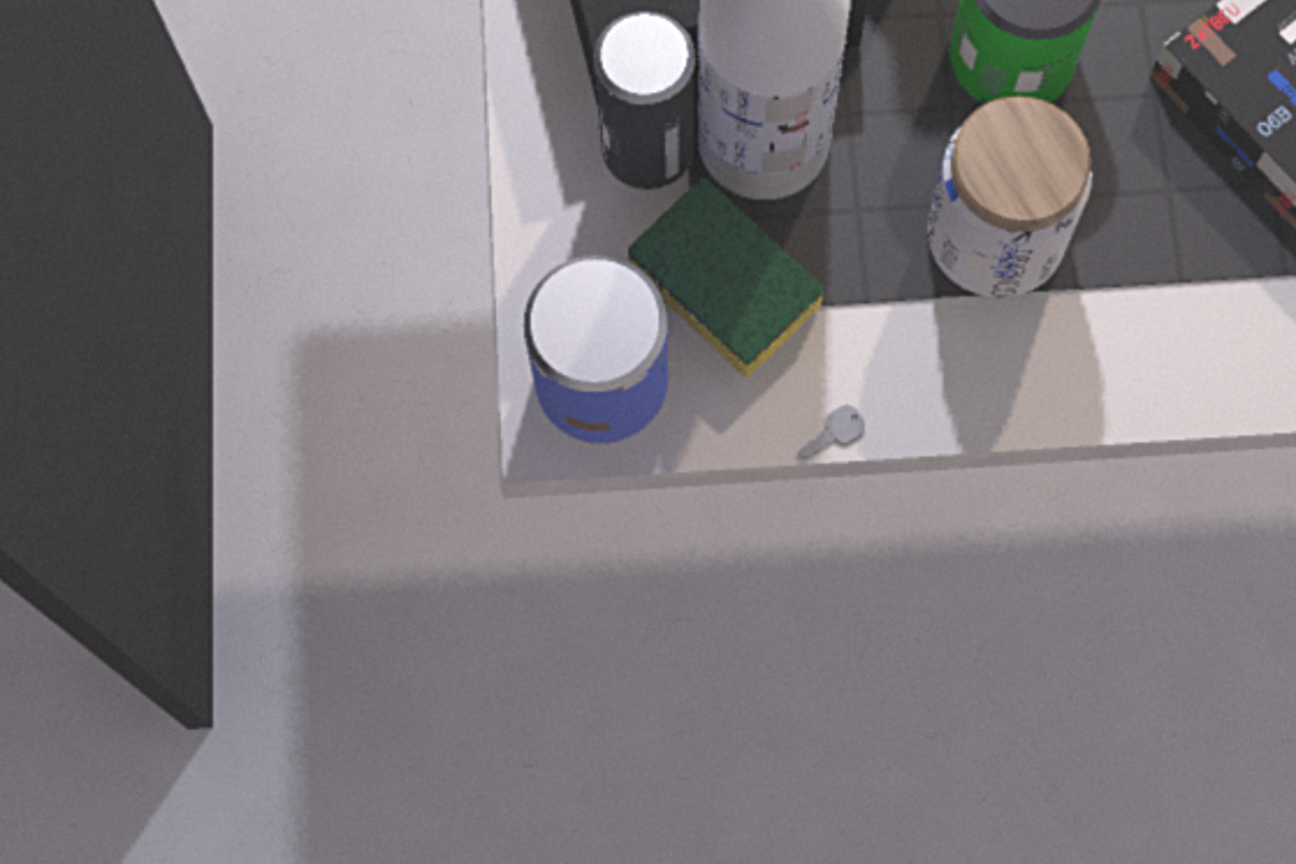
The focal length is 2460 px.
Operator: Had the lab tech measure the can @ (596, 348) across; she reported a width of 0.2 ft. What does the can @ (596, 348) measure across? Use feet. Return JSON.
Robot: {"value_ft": 0.2}
